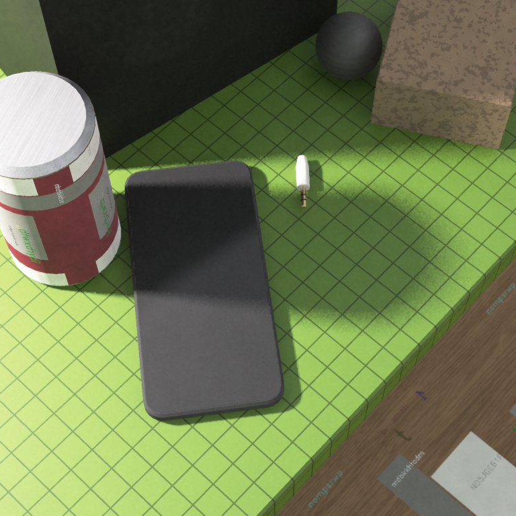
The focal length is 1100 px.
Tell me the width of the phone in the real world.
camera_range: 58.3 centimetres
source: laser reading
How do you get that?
Depth = 58.3 cm (as stated)
Opposite edges: (134, 298), (268, 281)
Size in pixels = sqrt((268 - 134)^2 + (298 - 281)^2) = 135 px
Real size = depth * size in pixels / focal length = 58.3 * 135 / 1100 = 7.2 cm
